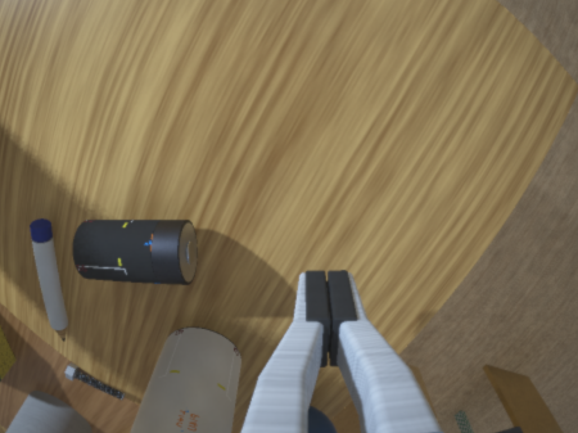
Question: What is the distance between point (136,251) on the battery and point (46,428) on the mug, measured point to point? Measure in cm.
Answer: ~26.1 cm

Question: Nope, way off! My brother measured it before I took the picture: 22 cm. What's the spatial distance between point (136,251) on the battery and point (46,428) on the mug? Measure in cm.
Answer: 22 cm

